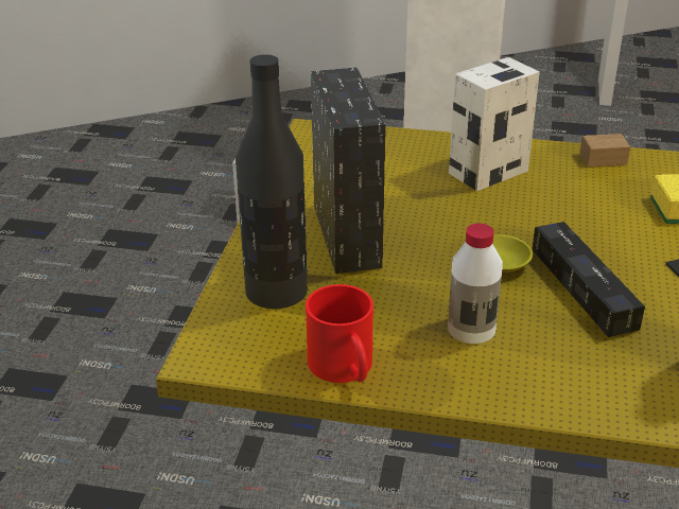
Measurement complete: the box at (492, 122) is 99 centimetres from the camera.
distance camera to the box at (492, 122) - 99 centimetres
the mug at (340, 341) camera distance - 76 centimetres
